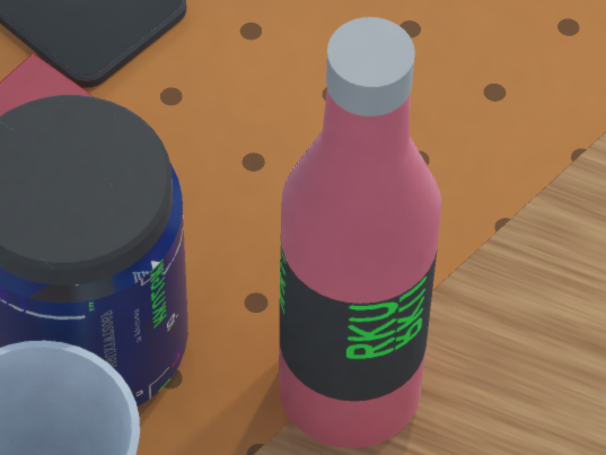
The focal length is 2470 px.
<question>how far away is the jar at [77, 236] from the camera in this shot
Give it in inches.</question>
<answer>36.9 in</answer>
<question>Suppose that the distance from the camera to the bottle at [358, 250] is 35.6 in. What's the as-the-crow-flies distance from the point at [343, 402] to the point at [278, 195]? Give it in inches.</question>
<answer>5.3 in</answer>
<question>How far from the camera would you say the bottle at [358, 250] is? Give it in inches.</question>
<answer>35.6 in</answer>
